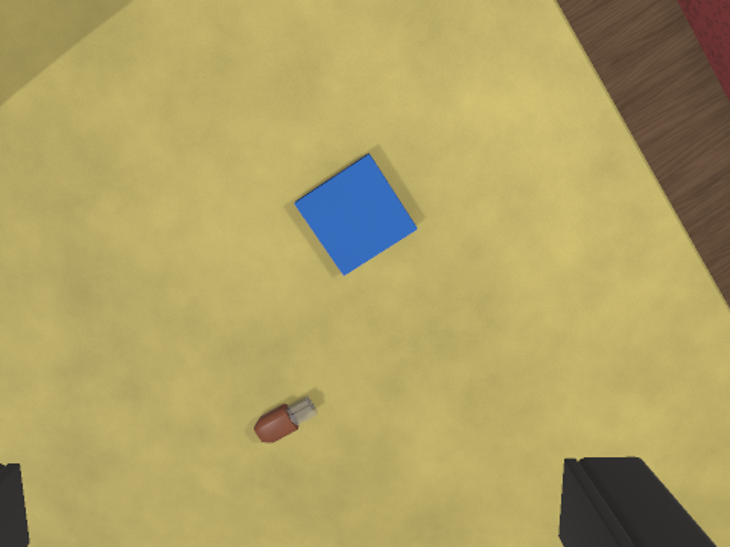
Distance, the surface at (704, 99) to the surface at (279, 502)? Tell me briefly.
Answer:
About 0.932 m, straight-line.
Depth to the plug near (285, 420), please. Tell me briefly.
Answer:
It's about 0.404 m away.
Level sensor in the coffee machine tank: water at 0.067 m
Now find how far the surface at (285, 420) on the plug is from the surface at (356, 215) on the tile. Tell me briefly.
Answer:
Around 0.134 m.
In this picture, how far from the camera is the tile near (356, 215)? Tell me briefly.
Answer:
Somewhere near 0.374 m.
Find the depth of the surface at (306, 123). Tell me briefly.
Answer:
It's about 0.37 m away.
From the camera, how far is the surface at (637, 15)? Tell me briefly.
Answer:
The depth is 0.992 m.
